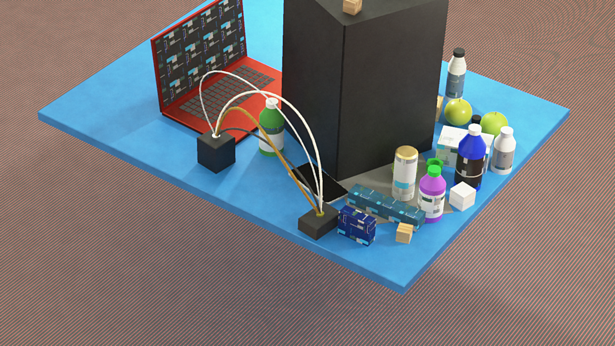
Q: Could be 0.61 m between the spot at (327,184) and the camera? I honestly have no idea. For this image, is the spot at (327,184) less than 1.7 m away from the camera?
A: no
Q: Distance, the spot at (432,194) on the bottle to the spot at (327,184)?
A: Approximately 0.28 m.
